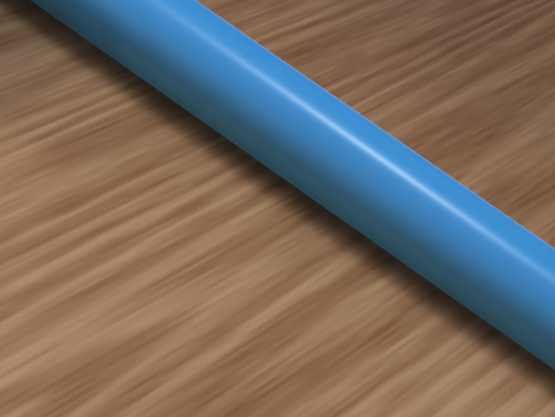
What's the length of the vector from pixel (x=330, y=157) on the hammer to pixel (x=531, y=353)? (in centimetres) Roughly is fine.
Around 7 cm, point to point.

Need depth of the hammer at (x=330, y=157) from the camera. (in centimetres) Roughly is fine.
The depth is 46 cm.

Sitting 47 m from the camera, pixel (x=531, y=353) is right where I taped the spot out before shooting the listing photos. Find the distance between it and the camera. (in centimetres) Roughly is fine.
Roughly 47 cm. The 47 m figure must have the wrong number or unit.

